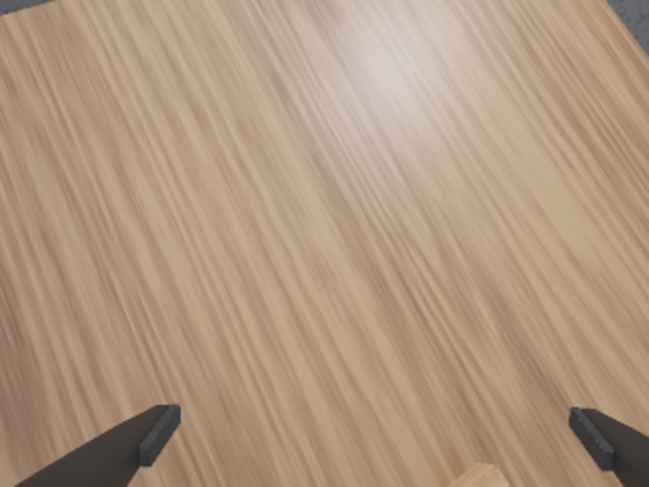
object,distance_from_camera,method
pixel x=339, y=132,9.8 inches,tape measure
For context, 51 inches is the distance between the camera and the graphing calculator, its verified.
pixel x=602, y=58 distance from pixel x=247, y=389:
9.5 inches
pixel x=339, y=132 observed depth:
9.8 inches
